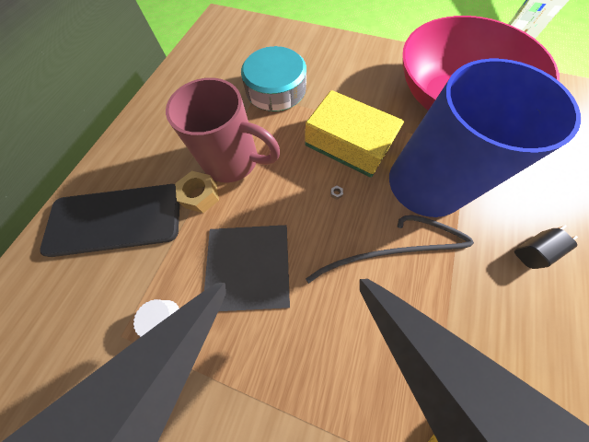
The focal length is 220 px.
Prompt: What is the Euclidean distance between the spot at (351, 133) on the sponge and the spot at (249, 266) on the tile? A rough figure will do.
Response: 18 cm.

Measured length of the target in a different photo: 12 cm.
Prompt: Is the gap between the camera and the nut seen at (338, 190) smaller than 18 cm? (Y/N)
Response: N.

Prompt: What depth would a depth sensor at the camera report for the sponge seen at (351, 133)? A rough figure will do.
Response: 24 cm.

